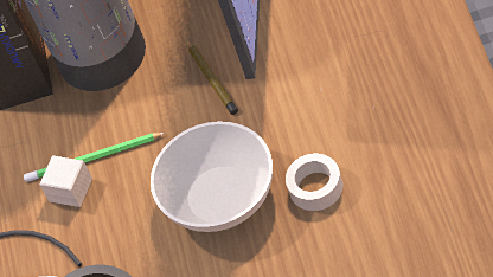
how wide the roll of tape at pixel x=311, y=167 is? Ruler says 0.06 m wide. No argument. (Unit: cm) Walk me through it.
Real size = 6.0 cm, as given
So the width is 6.0 cm.
